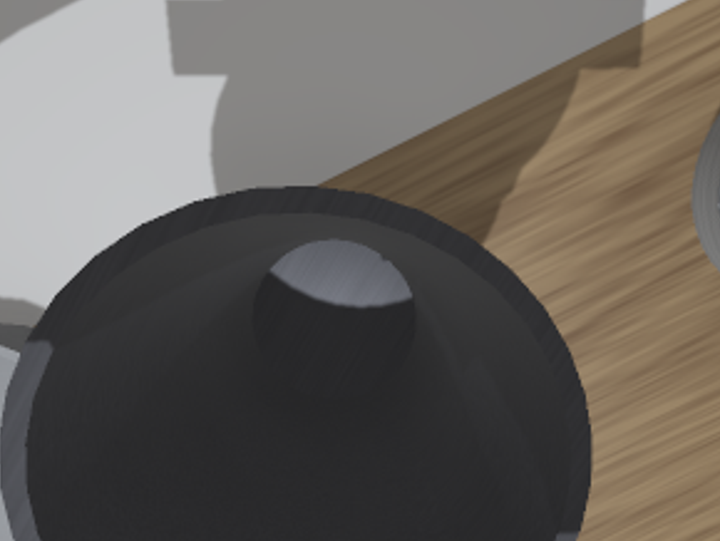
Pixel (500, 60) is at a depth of 0.18 metres.
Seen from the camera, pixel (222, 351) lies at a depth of 0.16 metres.
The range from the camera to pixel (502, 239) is 0.19 metres.
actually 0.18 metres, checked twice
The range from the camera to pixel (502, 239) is 0.18 metres.
